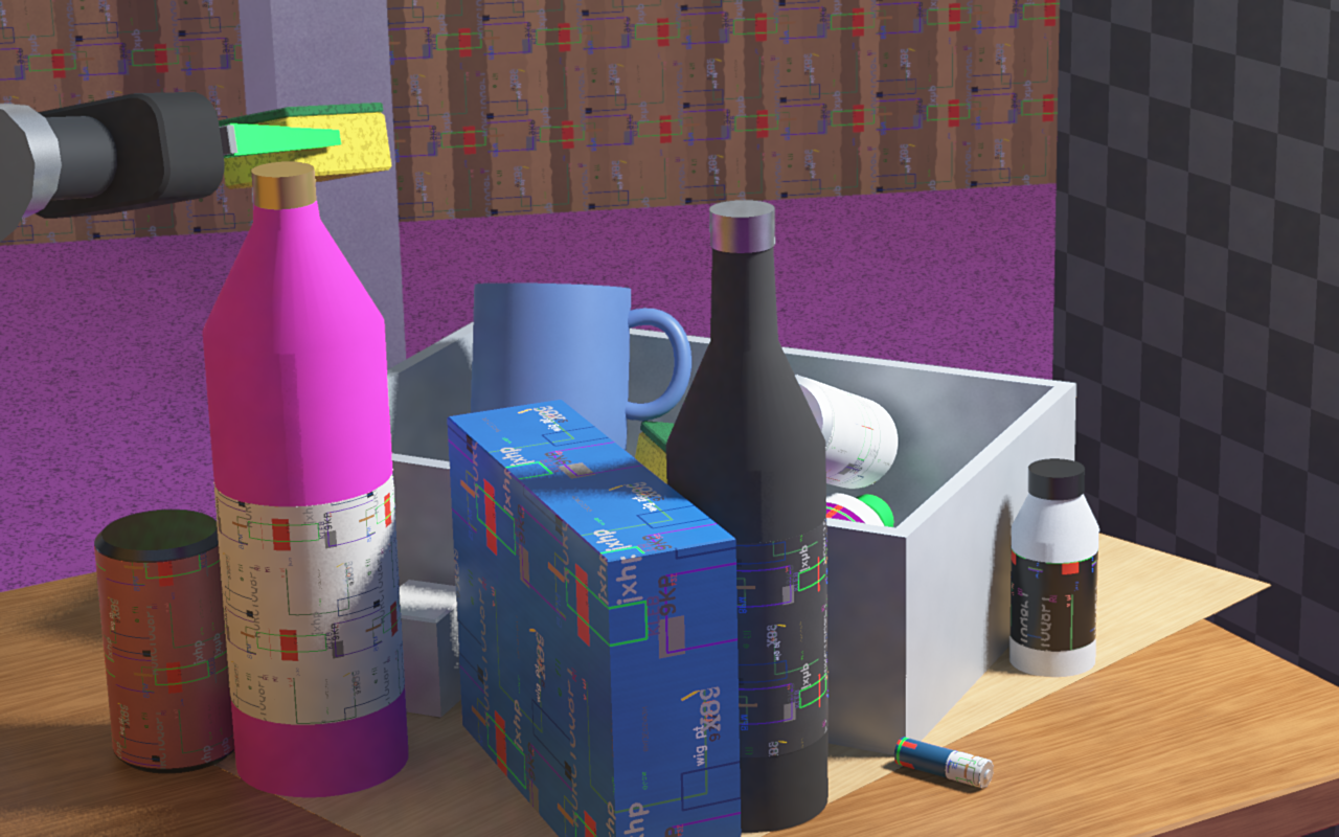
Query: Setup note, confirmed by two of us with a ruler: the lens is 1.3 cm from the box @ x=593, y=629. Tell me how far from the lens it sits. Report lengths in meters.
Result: I think there's been a mix-up: it looks like 1.3 m, not 1.3 cm.
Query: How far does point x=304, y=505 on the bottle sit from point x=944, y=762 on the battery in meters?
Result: 0.3 m.
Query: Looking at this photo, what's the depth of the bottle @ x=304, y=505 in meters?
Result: 1.4 m.
